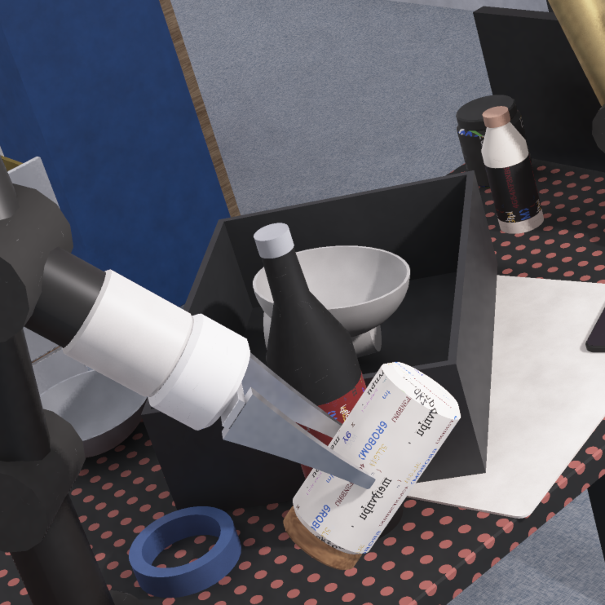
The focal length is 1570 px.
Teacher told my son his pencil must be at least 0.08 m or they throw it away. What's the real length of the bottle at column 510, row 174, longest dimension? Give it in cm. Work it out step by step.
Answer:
Depth ≈ 181.6 cm
Edge pixels: (494, 108), (524, 231)
Size in pixels = √((524 - 494)² + (231 - 108)²) = 127 px
True size = depth × size in pixels / focal length = 181.6 × 127 / 1570 = 14.7 cm
